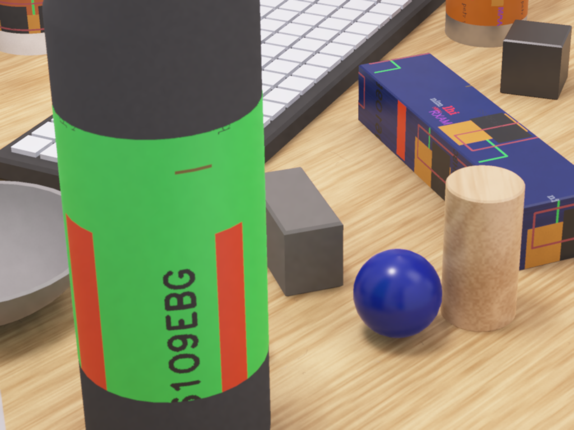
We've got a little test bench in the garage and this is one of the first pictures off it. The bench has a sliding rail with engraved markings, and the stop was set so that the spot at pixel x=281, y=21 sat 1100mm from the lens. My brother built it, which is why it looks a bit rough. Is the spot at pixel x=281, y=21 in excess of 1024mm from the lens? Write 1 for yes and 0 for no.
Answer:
1
